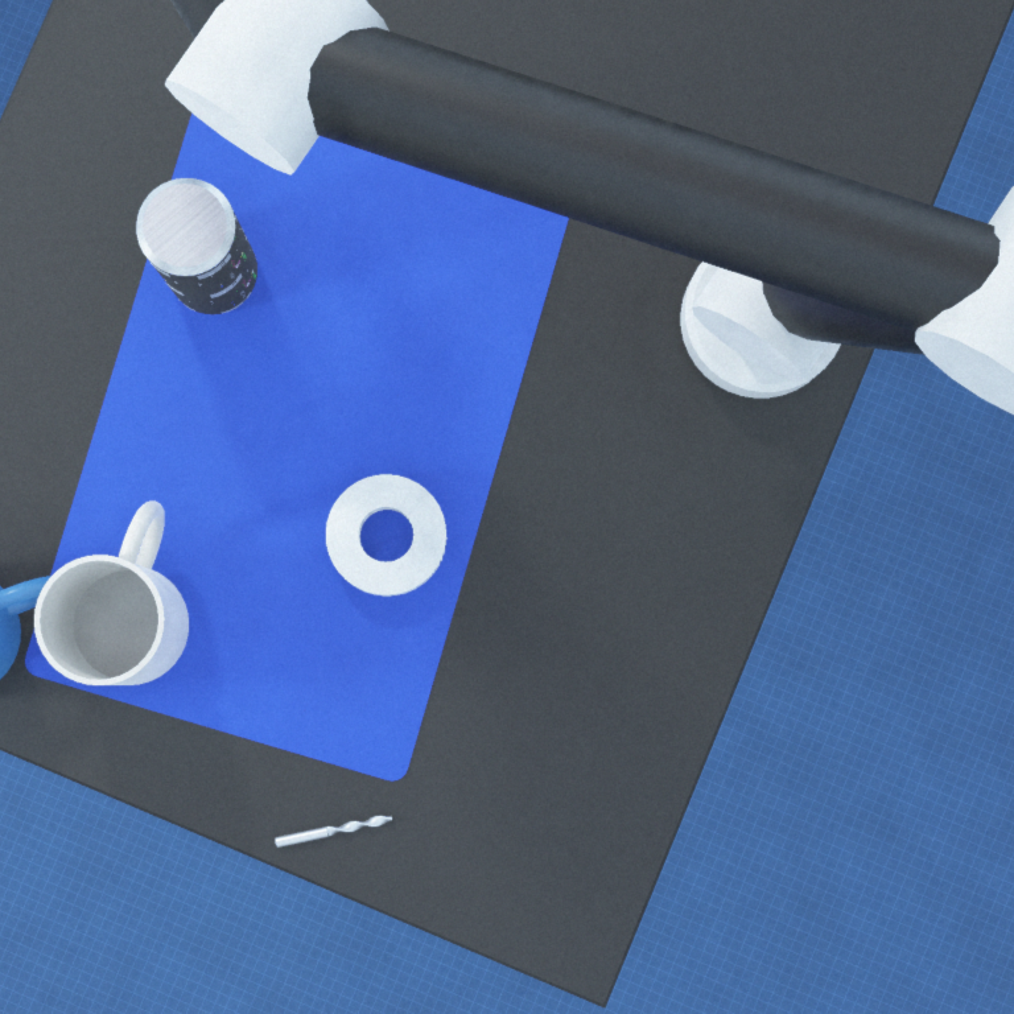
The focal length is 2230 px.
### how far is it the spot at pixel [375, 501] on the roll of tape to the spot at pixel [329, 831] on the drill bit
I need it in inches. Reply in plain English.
7.6 inches or so.

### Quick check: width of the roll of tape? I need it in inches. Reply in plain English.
Approximately 2.7 inches.

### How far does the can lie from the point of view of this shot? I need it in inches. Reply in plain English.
Depth: 46.8 inches.

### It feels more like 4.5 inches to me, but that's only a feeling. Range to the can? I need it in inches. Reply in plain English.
The can sits about 46.8 inches away.

